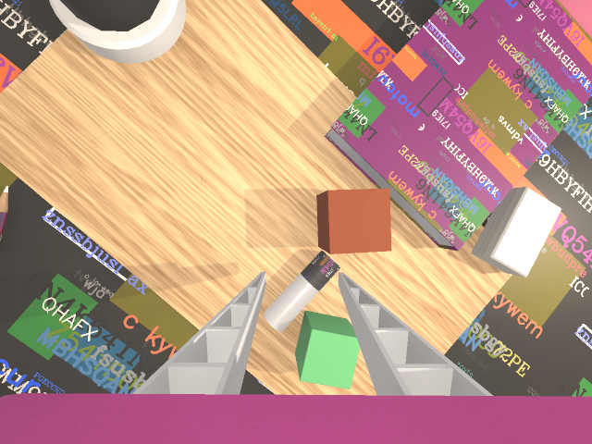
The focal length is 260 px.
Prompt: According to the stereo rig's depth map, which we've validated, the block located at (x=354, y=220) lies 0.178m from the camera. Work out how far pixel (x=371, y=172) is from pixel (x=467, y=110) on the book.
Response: 0.089m

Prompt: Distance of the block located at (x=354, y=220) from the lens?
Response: 0.178m

